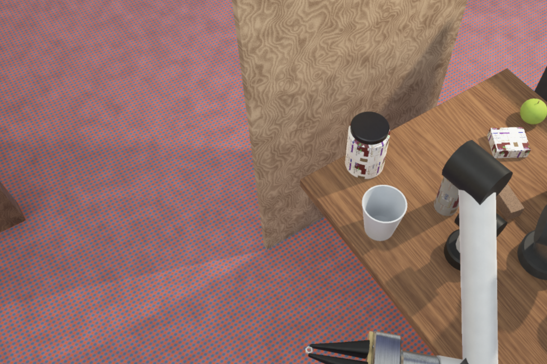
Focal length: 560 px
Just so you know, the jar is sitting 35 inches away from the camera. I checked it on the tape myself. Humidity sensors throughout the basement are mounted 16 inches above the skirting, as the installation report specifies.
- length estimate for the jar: 5 inches
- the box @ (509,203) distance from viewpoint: 36 inches
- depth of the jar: 35 inches
